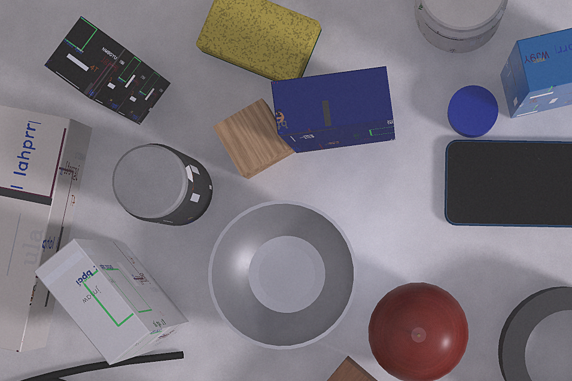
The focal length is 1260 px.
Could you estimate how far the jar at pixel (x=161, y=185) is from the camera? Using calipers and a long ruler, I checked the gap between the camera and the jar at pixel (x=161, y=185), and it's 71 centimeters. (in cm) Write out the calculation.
Depth ≈ 71.0 cm, as given
No estimate is needed, so the answer is 71.0 cm.
